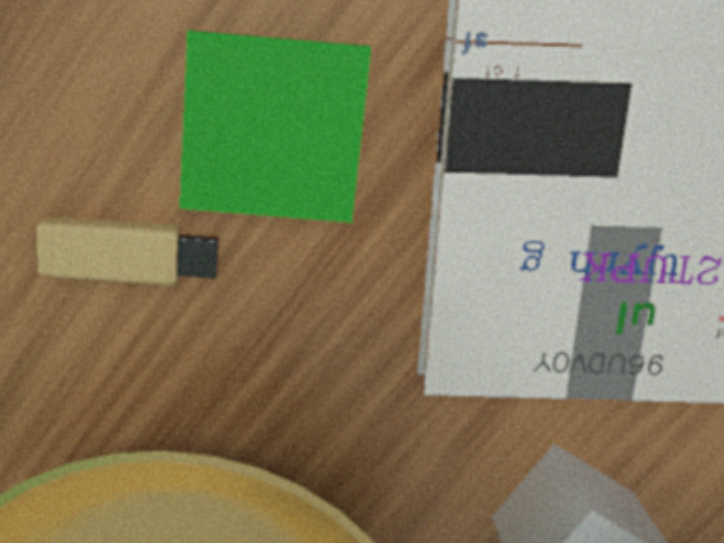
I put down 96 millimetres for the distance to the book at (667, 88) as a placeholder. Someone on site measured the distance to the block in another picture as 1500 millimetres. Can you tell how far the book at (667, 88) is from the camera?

212 millimetres

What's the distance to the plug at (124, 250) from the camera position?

220 millimetres

